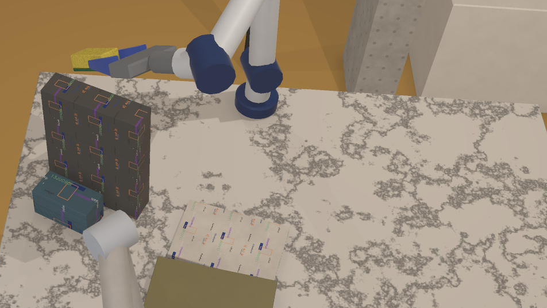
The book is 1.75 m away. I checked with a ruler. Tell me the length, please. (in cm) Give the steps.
Depth ≈ 175.0 cm (as stated)
Edge pixels: (178, 228), (281, 256)
Apparent span = √((281 - 178)² + (256 - 228)²) = 107 px
Focal length ≈ 870 px
Actual span = depth × apparent span / focal length = 175.0 × 107 / 870 = 21.5 cm
